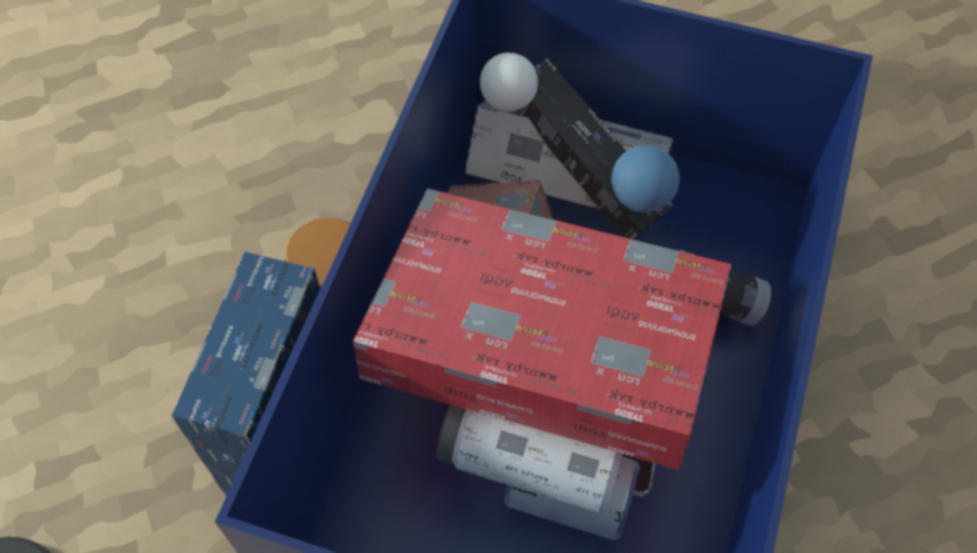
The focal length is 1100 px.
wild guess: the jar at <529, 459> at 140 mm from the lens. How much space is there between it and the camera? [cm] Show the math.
Actual span: about 15.1 cm
Endpoints: (440, 434), (613, 484)
Span in pixels = sqrt((613 - 440)^2 + (484 - 434)^2) = 180 px
Depth = focal length * actual span / span in pixels = 1100 * 15.1 / 180 = 92.3 cm
